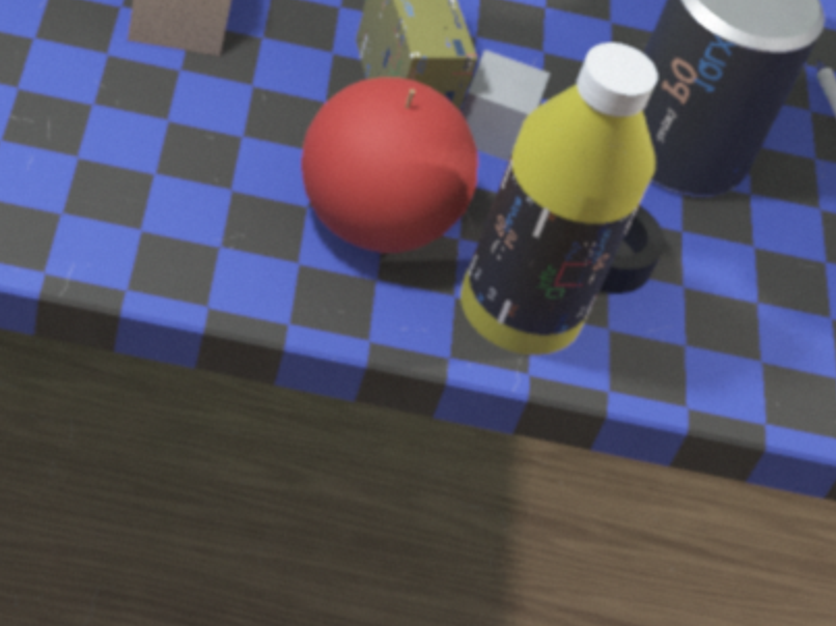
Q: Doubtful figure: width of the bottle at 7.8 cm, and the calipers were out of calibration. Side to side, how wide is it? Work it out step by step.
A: Distance ≈ 81.1 cm
Edges: (505, 173), (629, 223)
Apparent size = √((629 - 505)² + (223 - 173)²) = 134 px
Focal length ≈ 1870 px
Physical size = distance × apparent size / focal length = 81.1 × 134 / 1870 = 5.8 cm
